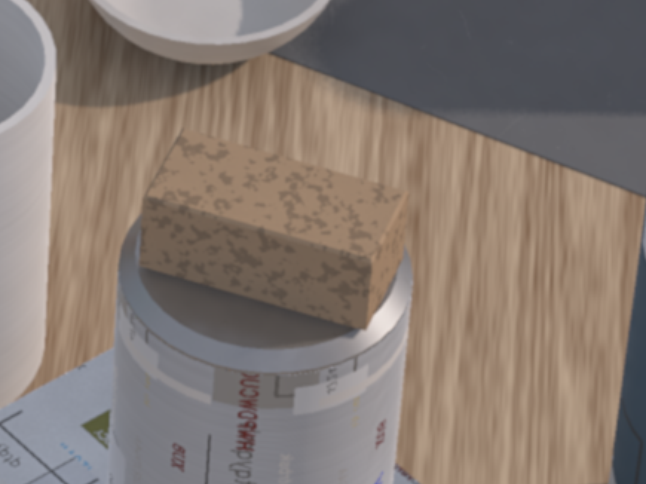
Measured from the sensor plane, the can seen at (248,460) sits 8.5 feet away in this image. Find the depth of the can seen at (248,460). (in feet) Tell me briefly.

The distance from the camera to the can seen at (248,460) is 8.5 feet.

